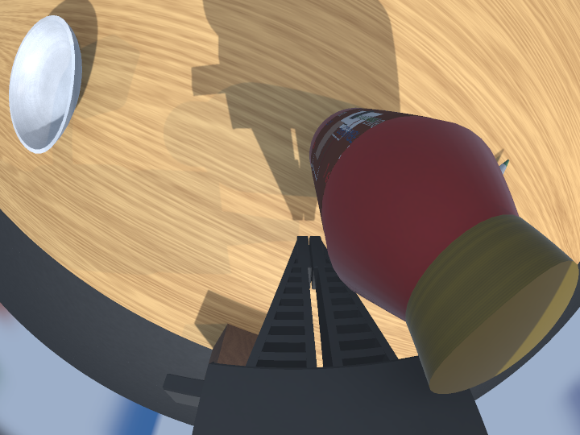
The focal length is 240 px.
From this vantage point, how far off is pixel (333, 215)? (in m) about 0.052 meters
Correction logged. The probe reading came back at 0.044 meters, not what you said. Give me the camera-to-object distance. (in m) 0.044 meters
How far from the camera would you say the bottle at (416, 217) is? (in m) about 0.03 meters
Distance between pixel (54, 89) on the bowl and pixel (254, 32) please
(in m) about 0.129 meters
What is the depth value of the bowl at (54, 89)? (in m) about 0.084 meters
